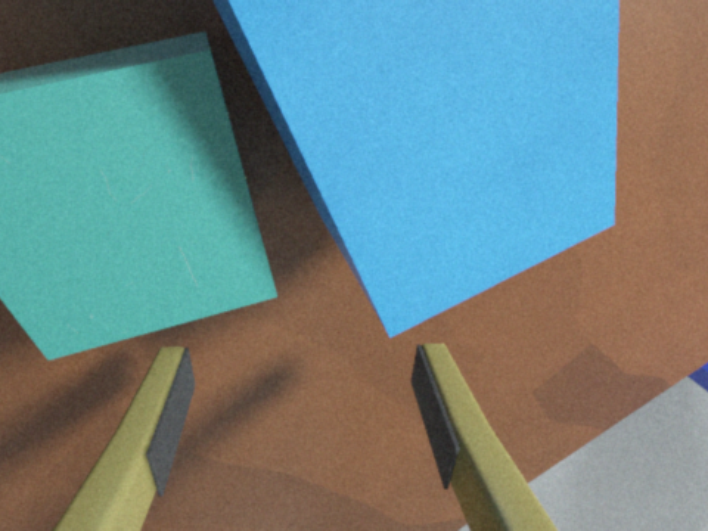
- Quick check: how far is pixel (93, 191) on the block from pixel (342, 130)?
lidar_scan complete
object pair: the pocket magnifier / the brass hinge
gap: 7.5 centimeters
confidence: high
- In the real scene, pixel (93, 191) on the block and pixel (342, 130) are separated by 4.2 centimeters, point to point.
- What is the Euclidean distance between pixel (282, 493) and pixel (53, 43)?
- In the real scene, pixel (282, 493) and pixel (53, 43) are separated by 21.5 centimeters, point to point.
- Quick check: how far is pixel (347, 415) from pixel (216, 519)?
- Going straight from pixel (347, 415) to pixel (216, 519) covers 9.4 centimeters.
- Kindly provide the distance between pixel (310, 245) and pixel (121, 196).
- Between pixel (310, 245) and pixel (121, 196), the distance is 7.8 centimeters.
